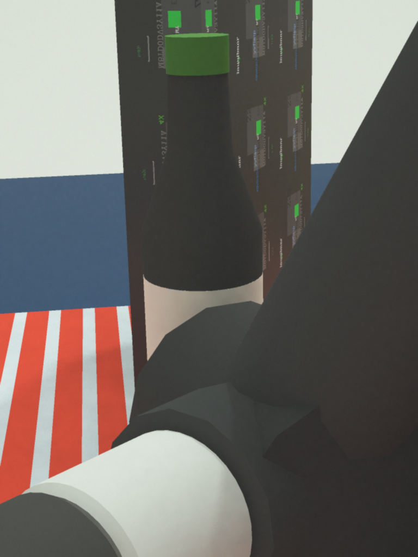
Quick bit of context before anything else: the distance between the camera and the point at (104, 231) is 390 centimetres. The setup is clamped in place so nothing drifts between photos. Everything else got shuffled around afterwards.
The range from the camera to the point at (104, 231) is 390 centimetres.
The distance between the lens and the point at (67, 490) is 28.6 centimetres.
